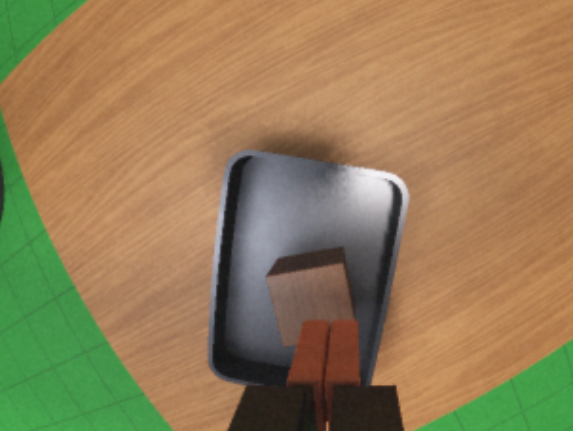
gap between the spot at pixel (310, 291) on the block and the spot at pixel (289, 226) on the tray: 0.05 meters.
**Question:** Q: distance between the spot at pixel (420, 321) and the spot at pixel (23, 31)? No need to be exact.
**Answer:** 0.37 meters

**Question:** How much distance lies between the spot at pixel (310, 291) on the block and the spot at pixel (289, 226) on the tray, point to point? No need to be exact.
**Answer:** 0.05 meters

